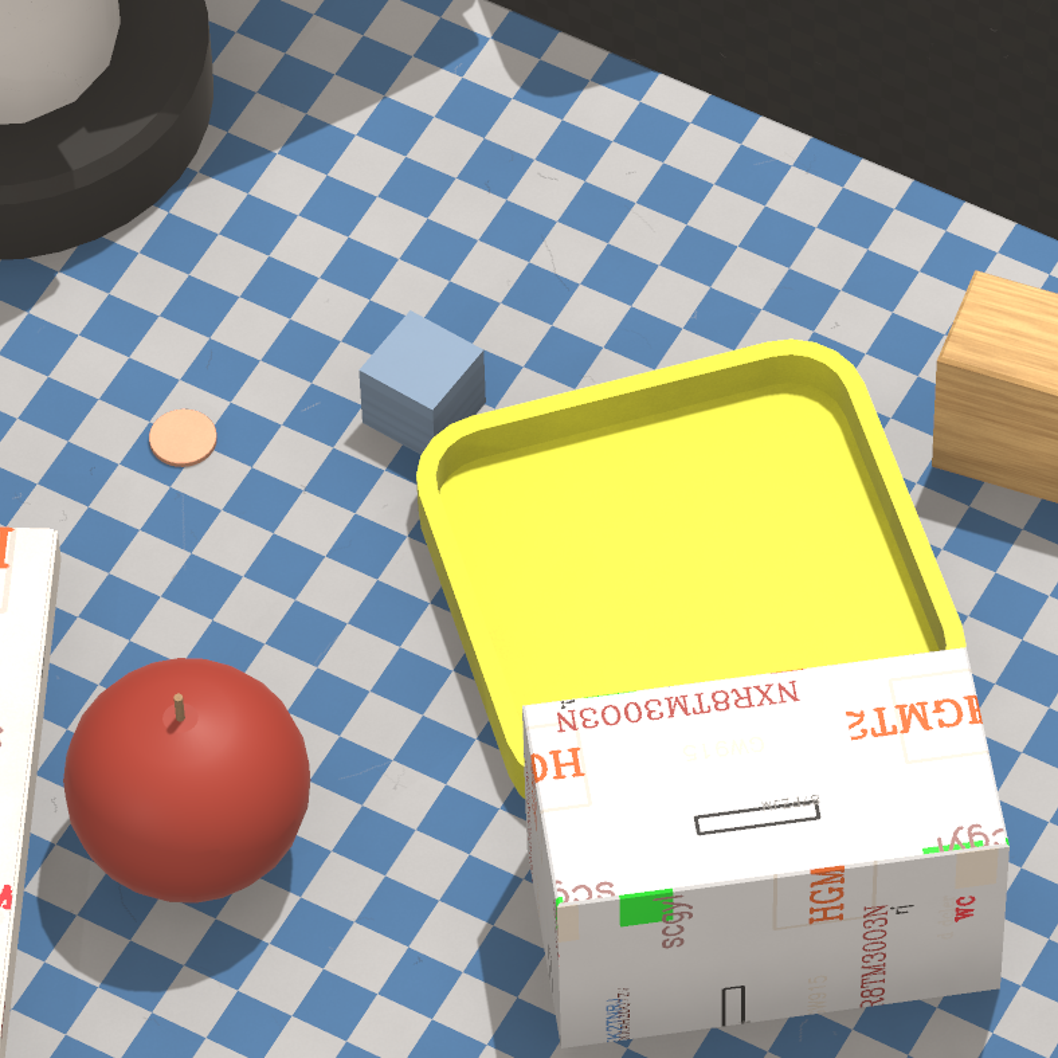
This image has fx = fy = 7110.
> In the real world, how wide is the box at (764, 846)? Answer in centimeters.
about 13 centimeters
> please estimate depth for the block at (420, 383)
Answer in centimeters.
about 208 centimeters
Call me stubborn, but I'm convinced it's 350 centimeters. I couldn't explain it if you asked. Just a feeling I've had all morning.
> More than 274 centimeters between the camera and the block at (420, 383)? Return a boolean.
false
